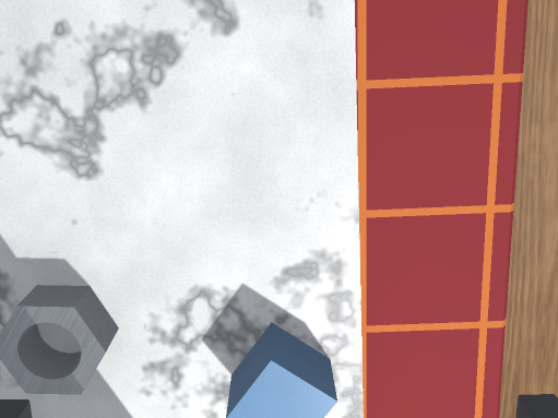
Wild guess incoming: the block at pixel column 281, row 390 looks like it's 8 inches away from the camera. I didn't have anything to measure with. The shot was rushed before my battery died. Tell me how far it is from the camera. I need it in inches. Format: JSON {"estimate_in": 9}
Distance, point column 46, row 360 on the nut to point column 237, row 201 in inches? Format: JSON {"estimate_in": 4}
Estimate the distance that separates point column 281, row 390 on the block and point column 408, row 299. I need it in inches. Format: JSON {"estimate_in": 3}
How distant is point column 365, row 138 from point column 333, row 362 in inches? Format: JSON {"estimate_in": 4}
